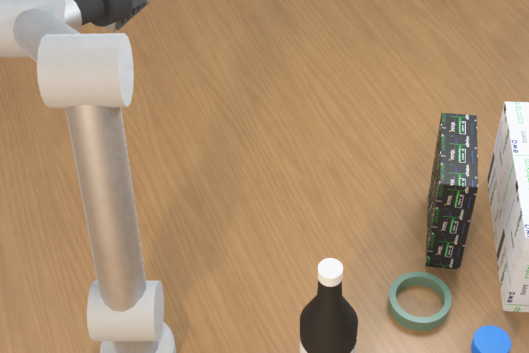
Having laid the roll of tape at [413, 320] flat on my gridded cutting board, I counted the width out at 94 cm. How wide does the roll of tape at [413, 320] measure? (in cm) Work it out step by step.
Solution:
94 cm can't be right, so I'll go by the picture.
Distance ≈ 128.1 cm
Edge pixels: (389, 296), (450, 306)
Span in the image = sqrt((450 - 389)^2 + (306 - 296)^2) = 62 px
Focal length ≈ 830 px
Actual span = distance * span in the image / focal length = 128.1 * 62 / 830 = 9.6 cm
